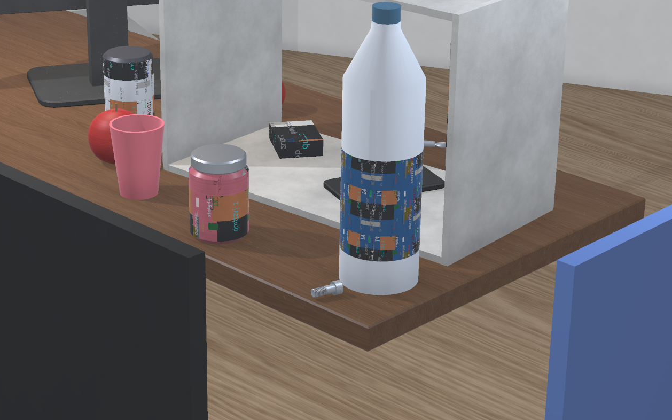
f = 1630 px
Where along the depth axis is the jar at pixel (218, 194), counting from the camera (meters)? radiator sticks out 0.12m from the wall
1.85 meters.
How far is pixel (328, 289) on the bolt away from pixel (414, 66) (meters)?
0.26 meters.
